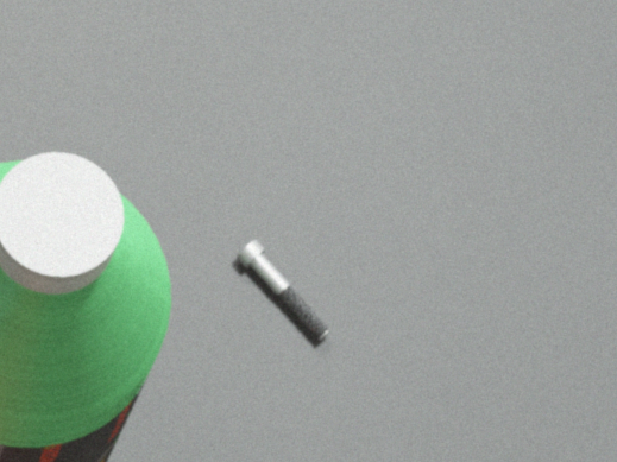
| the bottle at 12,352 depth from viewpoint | 745 mm |
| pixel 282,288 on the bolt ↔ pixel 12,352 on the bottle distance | 183 mm |
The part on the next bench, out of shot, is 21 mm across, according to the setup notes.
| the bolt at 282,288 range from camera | 917 mm |
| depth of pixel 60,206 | 721 mm |
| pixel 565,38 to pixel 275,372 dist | 143 mm |
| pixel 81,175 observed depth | 724 mm |
